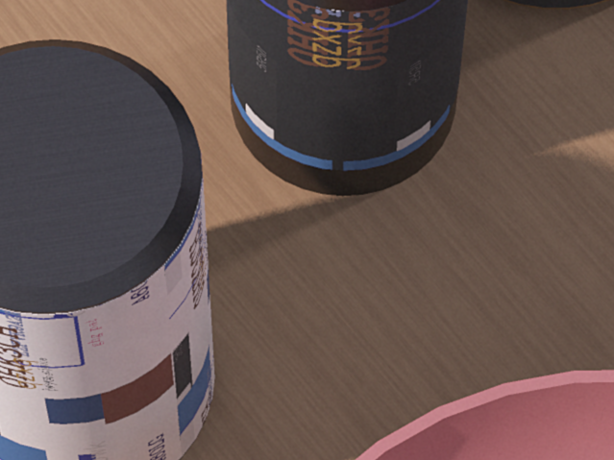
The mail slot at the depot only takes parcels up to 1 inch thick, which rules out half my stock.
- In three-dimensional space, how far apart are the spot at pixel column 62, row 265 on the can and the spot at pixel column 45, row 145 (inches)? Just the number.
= 1.1
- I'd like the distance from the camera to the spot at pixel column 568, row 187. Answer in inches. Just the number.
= 30.3
